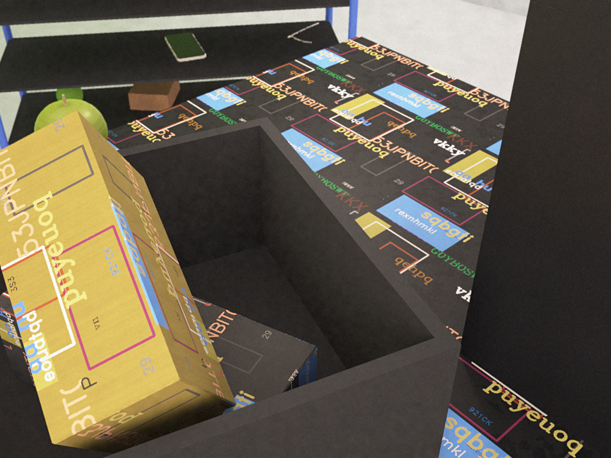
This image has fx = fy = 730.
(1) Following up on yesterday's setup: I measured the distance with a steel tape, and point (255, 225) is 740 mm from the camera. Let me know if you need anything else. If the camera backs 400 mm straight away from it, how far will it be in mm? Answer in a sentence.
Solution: It works out to 1140 mm.
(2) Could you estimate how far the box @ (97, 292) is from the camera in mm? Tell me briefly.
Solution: 425 mm from the camera.
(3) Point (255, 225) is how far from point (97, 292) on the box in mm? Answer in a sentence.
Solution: I get 326 mm.
